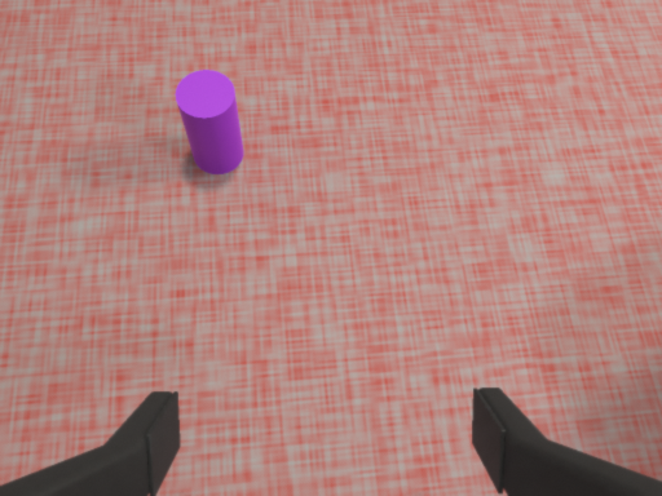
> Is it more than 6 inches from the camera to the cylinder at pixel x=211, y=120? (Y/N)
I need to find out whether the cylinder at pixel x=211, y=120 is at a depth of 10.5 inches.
Y
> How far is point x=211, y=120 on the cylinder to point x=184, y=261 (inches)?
2.5 inches
